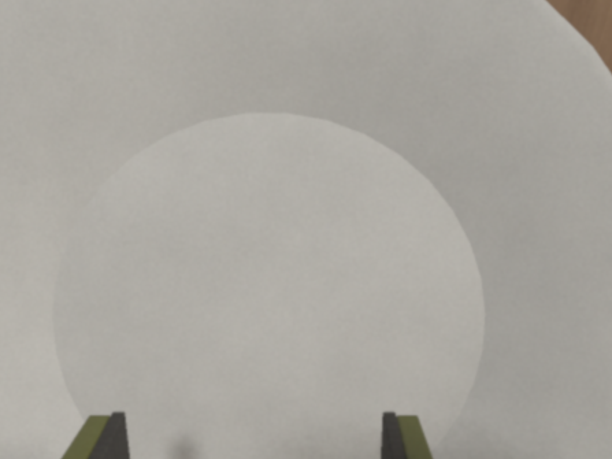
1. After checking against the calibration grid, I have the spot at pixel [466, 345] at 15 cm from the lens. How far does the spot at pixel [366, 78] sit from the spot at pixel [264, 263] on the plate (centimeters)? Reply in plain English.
4.5 cm
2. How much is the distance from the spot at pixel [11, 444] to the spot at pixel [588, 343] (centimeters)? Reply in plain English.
Straight line: 13.3 cm.
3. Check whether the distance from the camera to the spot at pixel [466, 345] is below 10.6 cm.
no
